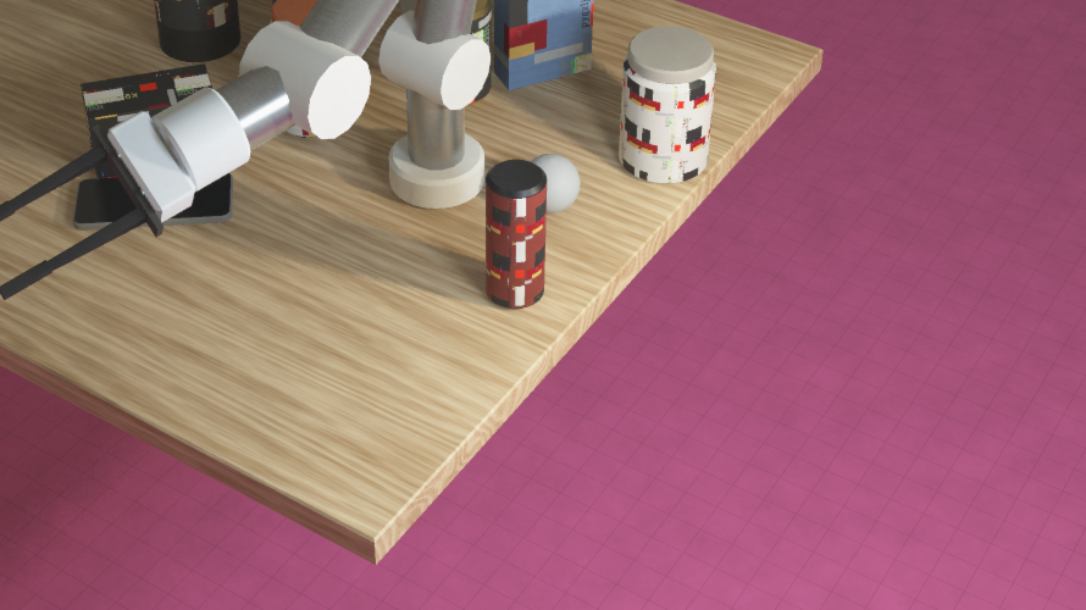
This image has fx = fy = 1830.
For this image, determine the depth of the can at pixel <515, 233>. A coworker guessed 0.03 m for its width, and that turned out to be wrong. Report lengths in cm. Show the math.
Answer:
Physical size: about 5.1 cm
Edges: (486, 234), (544, 234)
Size in pixels = 544 - 486 = 58 px
Distance = focal length * physical size / size in pixels = 1830 * 5.1 / 58 = 160.9 cm
